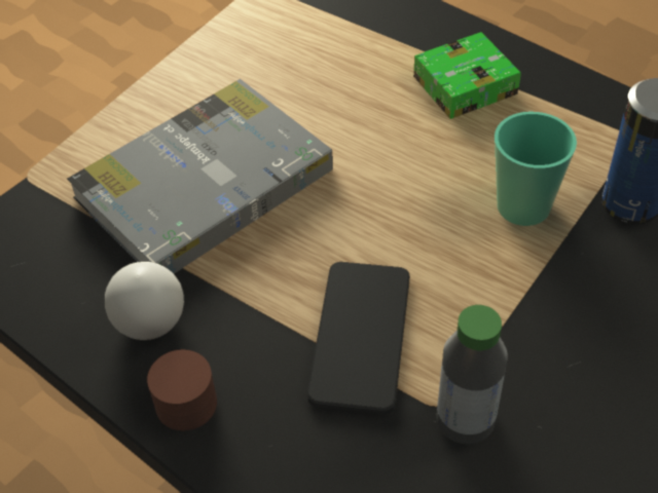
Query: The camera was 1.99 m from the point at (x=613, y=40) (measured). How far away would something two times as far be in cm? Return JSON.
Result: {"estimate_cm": 398}
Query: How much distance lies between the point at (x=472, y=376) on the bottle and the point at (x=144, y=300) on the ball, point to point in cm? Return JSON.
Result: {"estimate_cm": 22.7}
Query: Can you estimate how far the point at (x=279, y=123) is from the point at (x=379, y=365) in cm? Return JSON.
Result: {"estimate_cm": 23.8}
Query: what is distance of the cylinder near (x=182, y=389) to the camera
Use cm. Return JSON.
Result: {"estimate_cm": 64.9}
